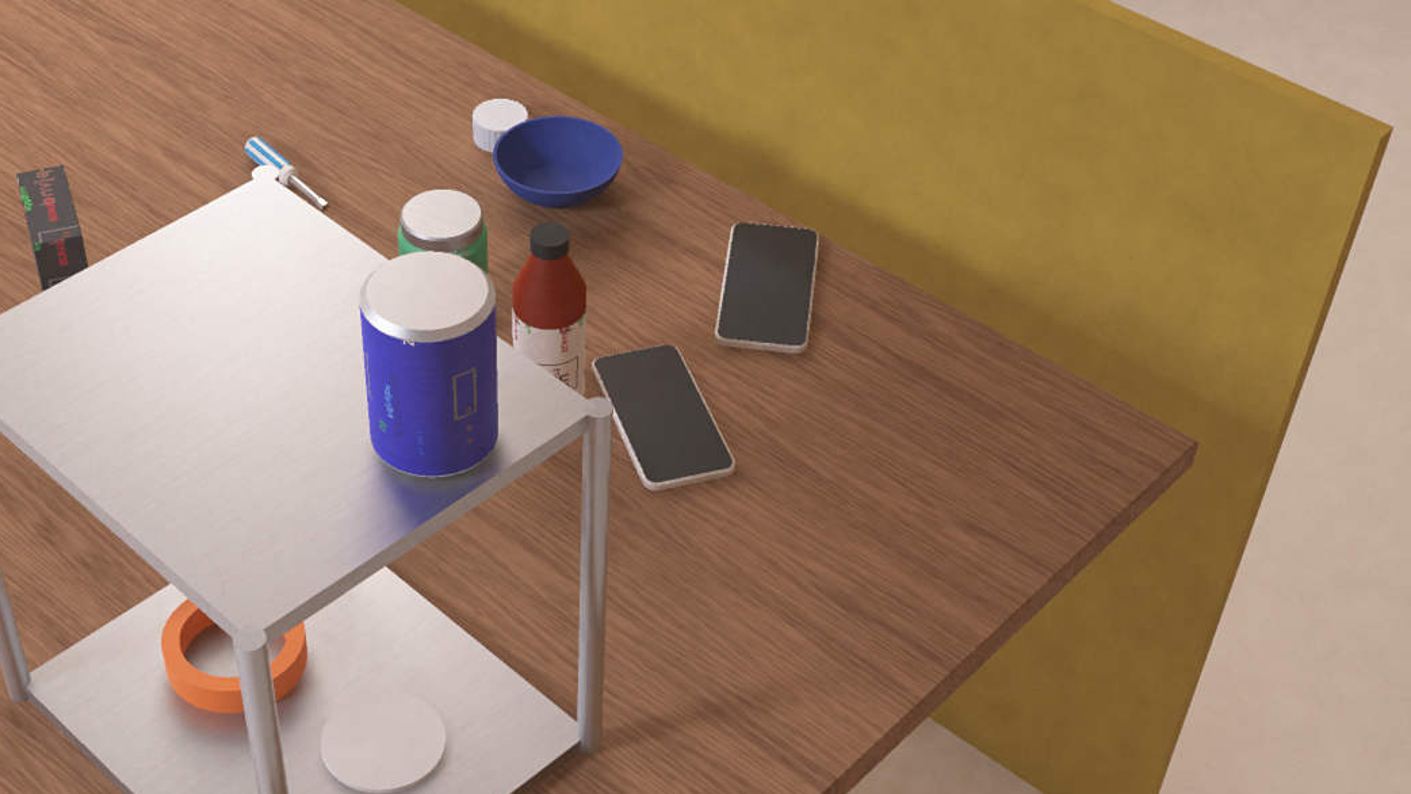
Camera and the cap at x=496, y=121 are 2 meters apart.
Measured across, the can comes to 0.074 meters.
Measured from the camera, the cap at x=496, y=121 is 2 meters away.
